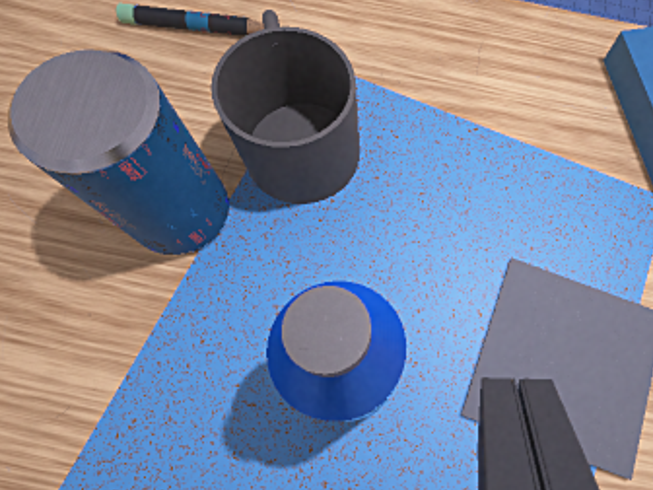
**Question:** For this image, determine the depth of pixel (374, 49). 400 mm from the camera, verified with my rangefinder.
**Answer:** 400 mm

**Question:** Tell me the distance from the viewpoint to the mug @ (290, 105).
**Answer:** About 382 mm

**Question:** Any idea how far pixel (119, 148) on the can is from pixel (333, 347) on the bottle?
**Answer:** About 140 mm

